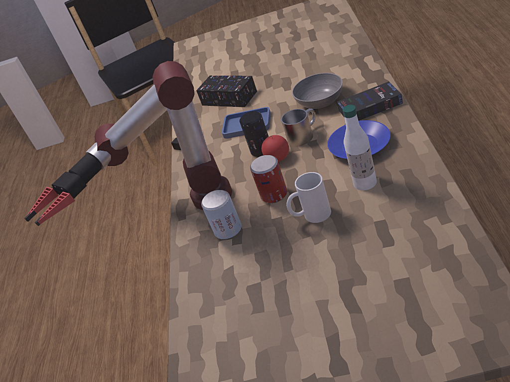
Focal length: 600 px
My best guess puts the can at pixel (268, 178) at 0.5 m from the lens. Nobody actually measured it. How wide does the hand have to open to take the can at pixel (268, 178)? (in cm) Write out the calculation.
Depth ≈ 154.9 cm
Edges: (255, 183), (282, 174)
Size in the image = sqrt((282 - 255)^2 + (183 - 174)^2) = 28 px
Physical size = depth * size in the image / focal length = 154.9 * 28 / 600 = 7.2 cm
